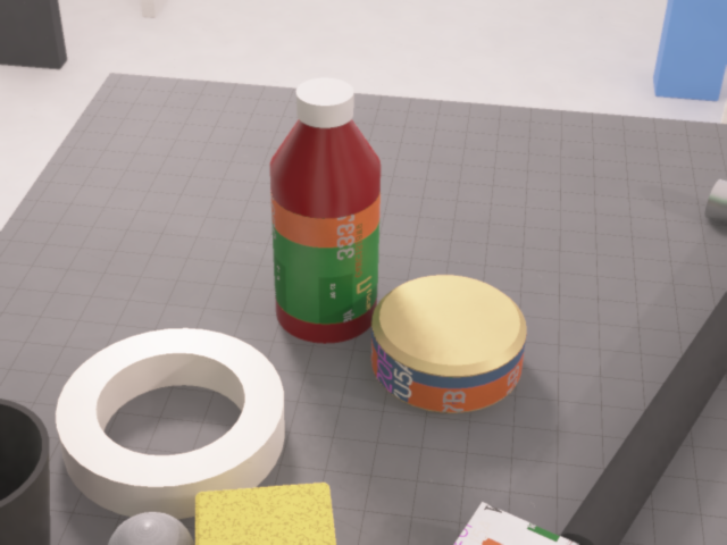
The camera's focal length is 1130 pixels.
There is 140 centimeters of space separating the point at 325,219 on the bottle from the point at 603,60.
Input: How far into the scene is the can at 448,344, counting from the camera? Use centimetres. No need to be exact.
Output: Seen from the camera, the can at 448,344 lies at a depth of 43 centimeters.
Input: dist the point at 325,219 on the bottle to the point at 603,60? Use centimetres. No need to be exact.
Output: Going straight from the point at 325,219 on the bottle to the point at 603,60 covers 140 centimeters.
